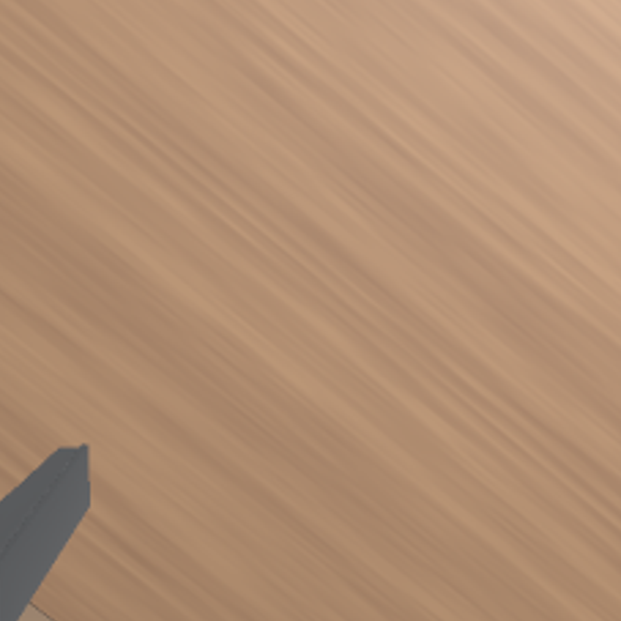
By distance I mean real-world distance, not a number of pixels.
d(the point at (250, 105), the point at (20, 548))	14.2 centimetres
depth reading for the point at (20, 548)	14.1 centimetres
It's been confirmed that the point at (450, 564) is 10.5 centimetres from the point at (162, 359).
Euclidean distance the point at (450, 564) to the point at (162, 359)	10.5 centimetres
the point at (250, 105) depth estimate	27.1 centimetres
